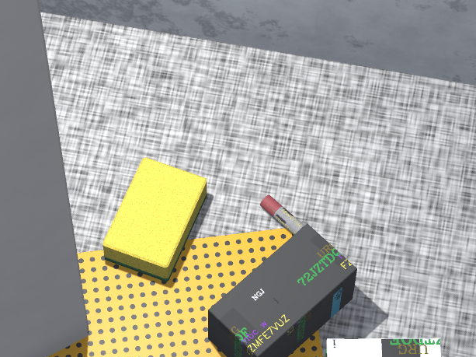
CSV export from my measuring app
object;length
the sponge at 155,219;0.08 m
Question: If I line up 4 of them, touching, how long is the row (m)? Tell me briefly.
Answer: That comes to 0.32 m.

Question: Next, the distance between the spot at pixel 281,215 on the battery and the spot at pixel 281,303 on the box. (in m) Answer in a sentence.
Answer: In the real scene, the spot at pixel 281,215 on the battery and the spot at pixel 281,303 on the box are separated by 0.1 m, point to point.

